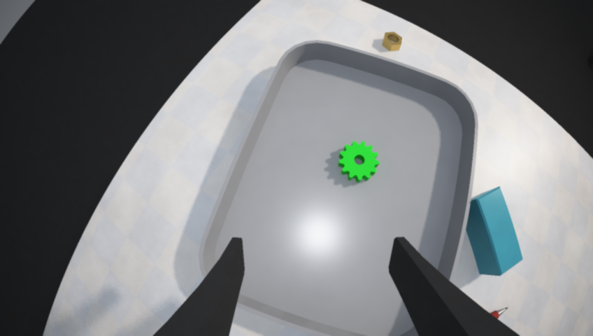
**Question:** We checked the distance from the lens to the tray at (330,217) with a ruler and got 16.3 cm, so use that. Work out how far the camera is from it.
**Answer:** 16.3 cm, as you mentioned.

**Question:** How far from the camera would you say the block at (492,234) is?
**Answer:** Depth: 13 cm.

